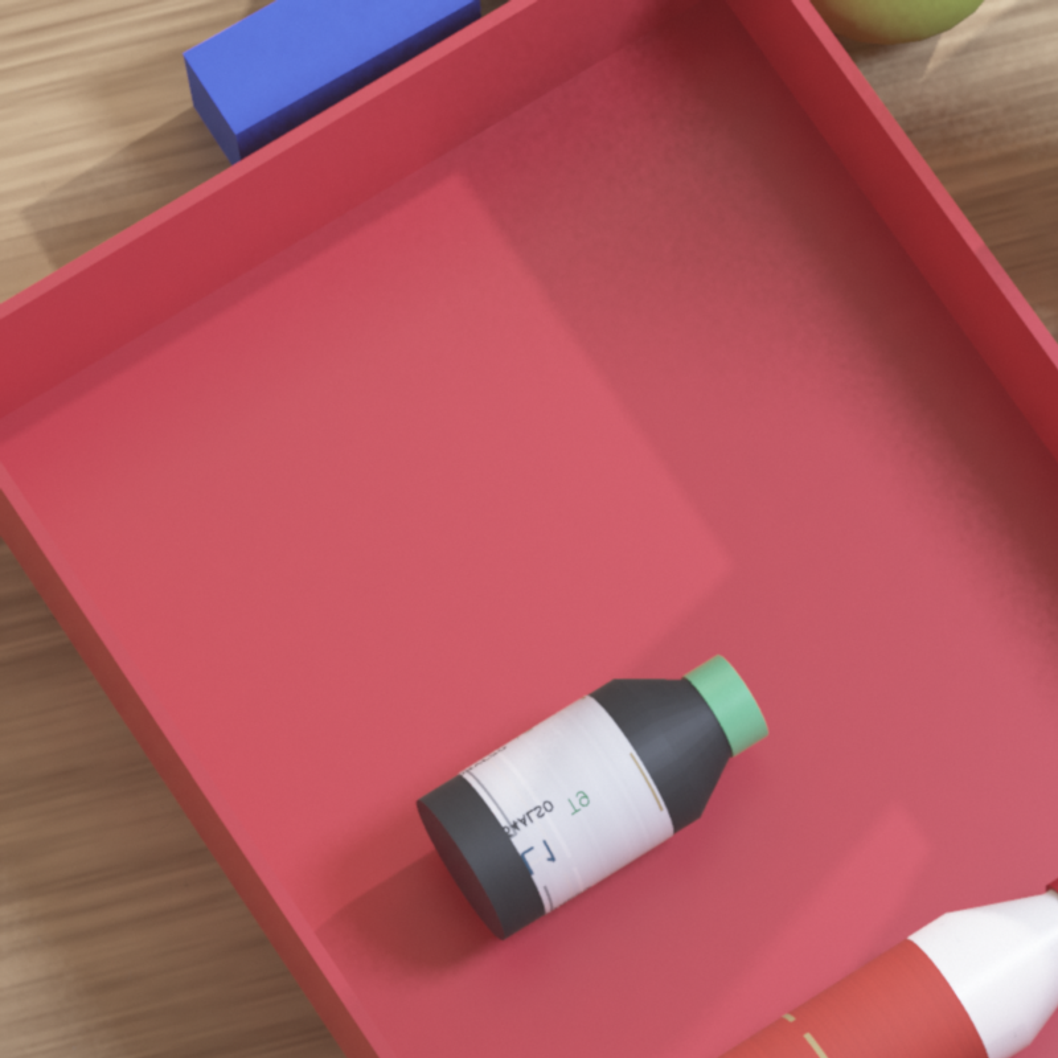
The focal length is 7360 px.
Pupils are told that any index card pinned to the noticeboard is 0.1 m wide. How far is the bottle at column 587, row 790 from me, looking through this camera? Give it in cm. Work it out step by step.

Real size ≈ 10.9 cm
Endpoints: (451, 875), (749, 691)
Size in the image = √((749 - 451)² + (875 - 691)²) = 350 px
Depth = focal length × real size / size in the image = 7360 × 10.9 / 350 = 229.2 cm
